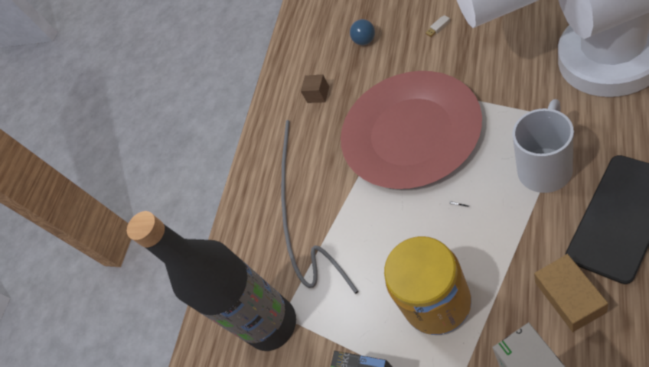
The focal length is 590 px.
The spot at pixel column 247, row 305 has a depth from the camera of 66.8 centimeters.
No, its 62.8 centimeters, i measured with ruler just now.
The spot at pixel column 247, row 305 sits 62.8 centimeters from the camera.
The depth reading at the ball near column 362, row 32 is 90.5 centimeters.
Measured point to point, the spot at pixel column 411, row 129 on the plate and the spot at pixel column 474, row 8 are 21.1 centimeters apart.
